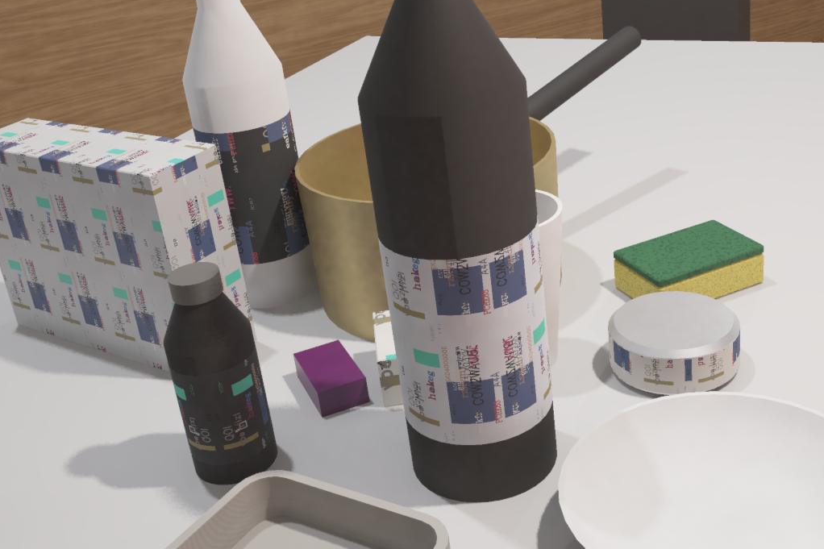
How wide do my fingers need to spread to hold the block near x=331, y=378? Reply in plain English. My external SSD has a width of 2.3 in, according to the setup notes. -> The block near x=331, y=378 has a width of 1.5 in.
